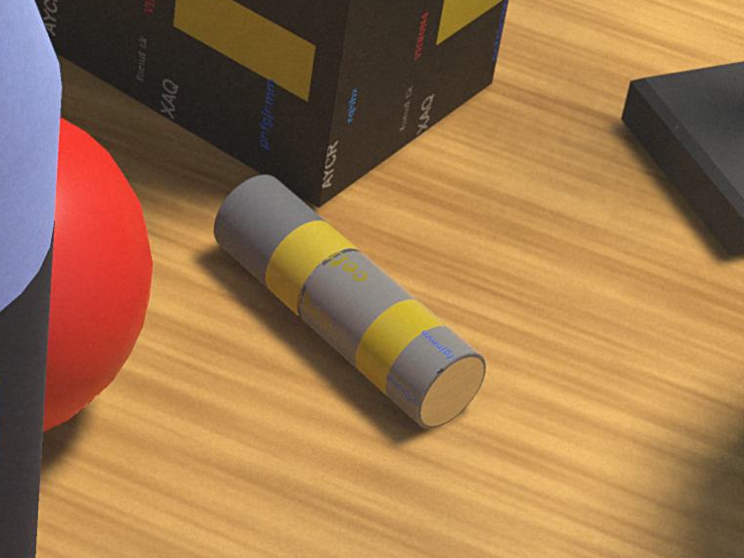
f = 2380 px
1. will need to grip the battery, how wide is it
Close to 18 millimeters.
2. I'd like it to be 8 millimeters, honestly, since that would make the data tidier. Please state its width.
18 millimeters or so.
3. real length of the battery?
67 millimeters.
